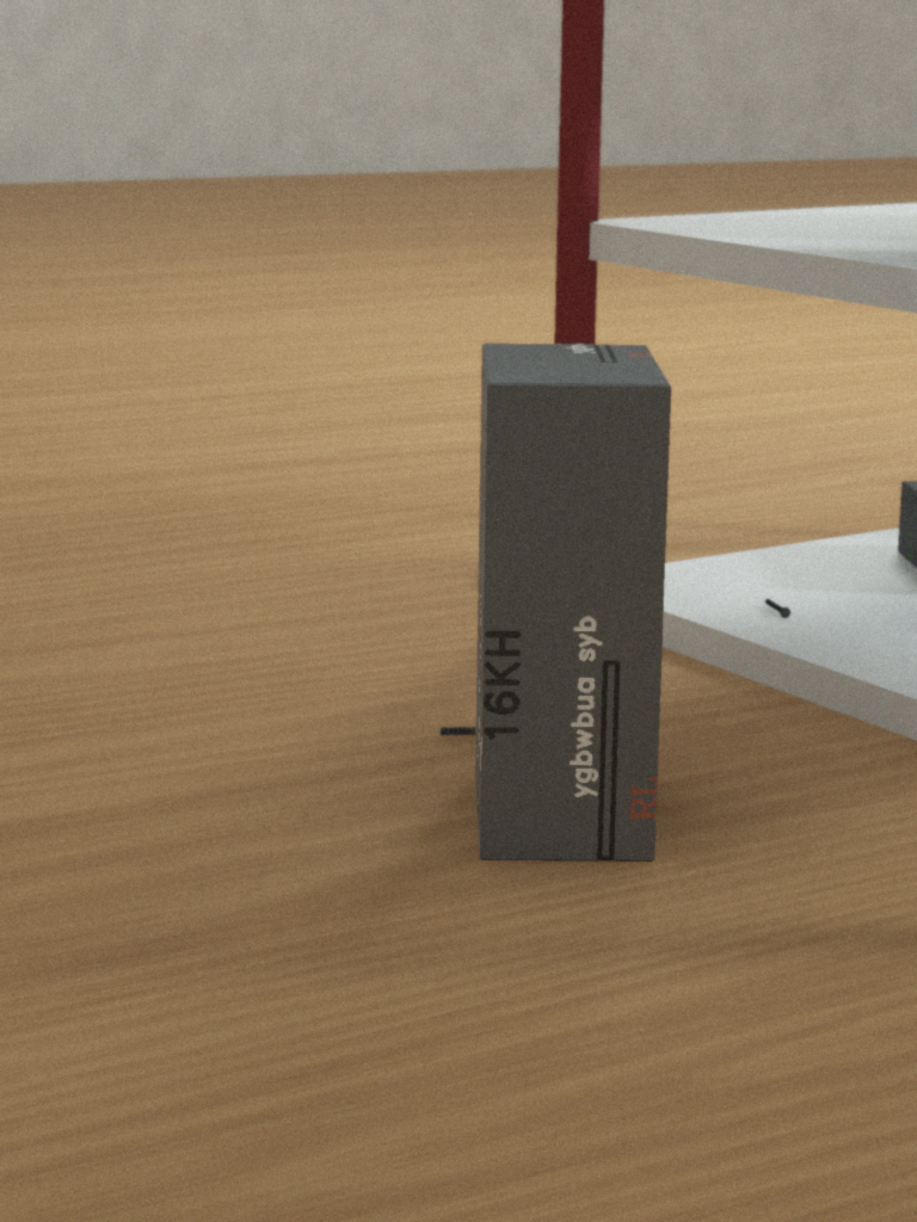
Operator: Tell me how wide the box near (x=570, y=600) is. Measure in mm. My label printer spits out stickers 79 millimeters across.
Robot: Around 63 millimeters.
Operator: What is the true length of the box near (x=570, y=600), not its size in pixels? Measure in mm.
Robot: Around 186 millimeters.
